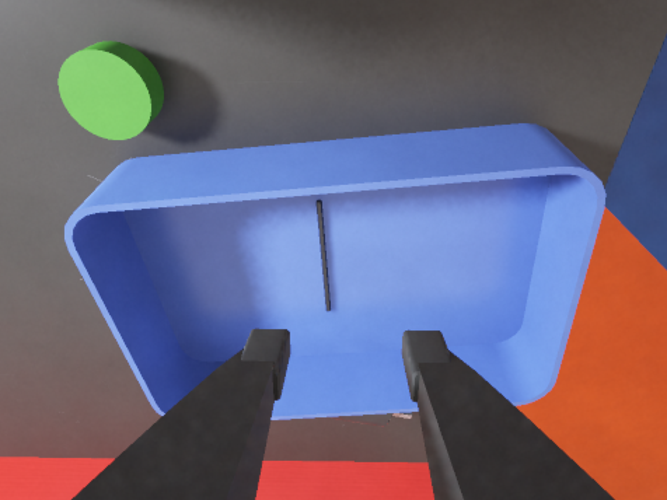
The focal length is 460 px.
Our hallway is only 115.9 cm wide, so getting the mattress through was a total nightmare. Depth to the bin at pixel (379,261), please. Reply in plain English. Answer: Relative to the camera, the bin at pixel (379,261) sits at a depth of 28.4 cm.
